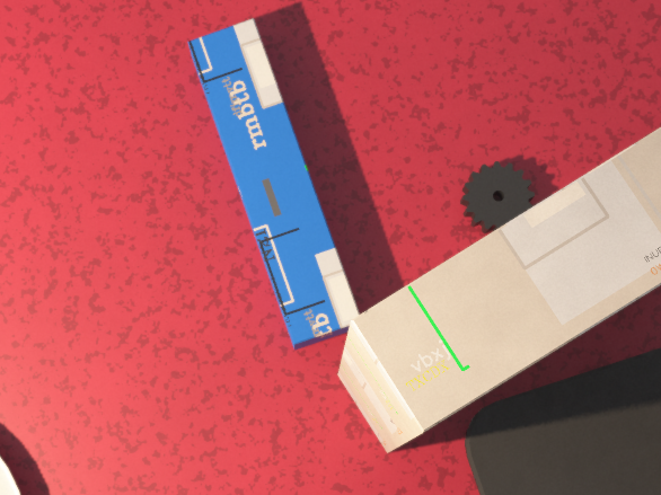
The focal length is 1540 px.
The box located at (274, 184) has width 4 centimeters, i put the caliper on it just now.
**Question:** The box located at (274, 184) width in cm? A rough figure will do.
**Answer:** 4 centimeters

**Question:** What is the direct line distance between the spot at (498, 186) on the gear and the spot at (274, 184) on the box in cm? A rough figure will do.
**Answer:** 13 centimeters

